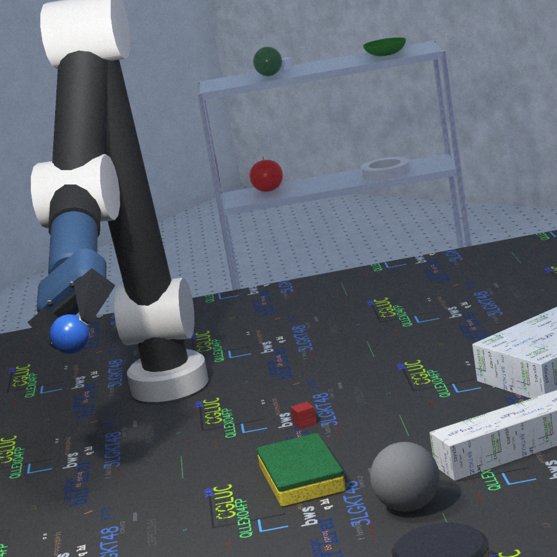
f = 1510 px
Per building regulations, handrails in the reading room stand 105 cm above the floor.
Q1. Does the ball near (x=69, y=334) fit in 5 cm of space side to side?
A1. Yes

